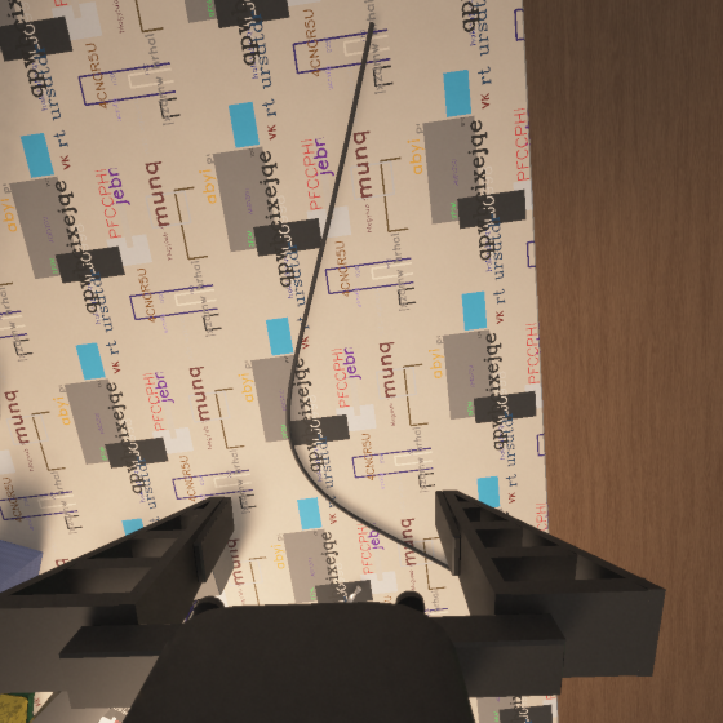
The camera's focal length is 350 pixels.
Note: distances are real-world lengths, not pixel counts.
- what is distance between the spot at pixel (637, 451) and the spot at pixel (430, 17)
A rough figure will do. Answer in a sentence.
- From the spot at pixel (637, 451) to the spot at pixel (430, 17) it is 138 cm.
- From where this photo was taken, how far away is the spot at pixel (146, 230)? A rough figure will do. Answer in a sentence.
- Seen from the camera, the spot at pixel (146, 230) lies at a depth of 26 cm.
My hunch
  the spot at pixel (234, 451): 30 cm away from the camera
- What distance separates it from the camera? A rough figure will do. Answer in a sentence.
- The camera is separated from the spot at pixel (234, 451) by 28 cm.
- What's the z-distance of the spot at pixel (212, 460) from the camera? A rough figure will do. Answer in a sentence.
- The camera depth at the spot at pixel (212, 460) is 28 cm.
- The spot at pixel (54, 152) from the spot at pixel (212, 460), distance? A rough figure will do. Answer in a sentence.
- A string stretched from the spot at pixel (54, 152) to the spot at pixel (212, 460) would measure 25 cm.
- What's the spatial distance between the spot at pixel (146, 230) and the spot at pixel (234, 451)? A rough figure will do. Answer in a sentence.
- In the real scene, the spot at pixel (146, 230) and the spot at pixel (234, 451) are separated by 18 cm, point to point.
